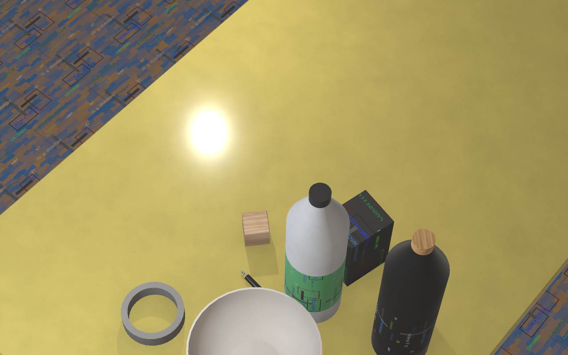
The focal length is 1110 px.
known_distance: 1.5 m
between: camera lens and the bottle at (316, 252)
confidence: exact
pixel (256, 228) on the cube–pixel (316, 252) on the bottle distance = 0.25 m
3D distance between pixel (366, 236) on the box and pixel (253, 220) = 0.2 m
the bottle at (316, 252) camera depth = 1.5 m
